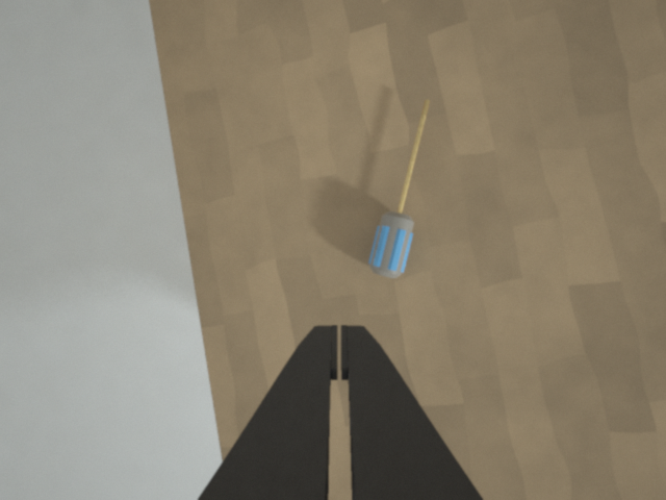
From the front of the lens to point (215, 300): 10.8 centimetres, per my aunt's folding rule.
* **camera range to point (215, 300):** 10.8 centimetres
